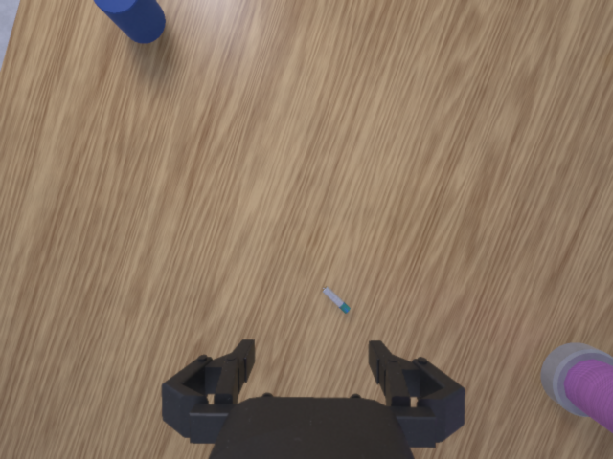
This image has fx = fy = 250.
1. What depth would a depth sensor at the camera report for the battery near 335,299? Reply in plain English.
Depth: 0.328 m.
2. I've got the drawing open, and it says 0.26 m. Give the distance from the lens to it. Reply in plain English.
Using the given value, 0.26 m.
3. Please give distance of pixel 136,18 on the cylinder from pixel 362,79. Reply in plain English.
Straight line: 0.226 m.
